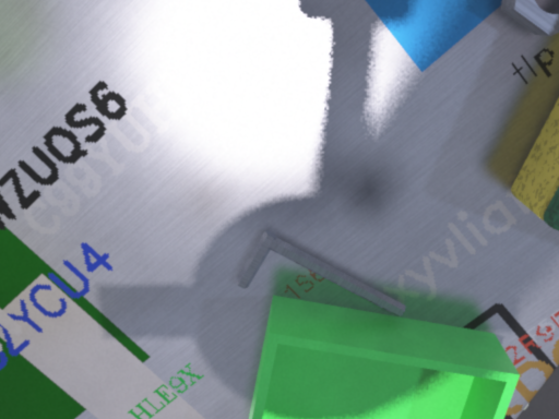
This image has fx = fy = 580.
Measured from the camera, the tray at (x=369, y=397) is 9.3 inches away.
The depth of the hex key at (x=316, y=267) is 8.6 inches.
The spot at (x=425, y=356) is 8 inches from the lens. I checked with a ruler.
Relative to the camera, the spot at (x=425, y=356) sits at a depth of 8 inches.
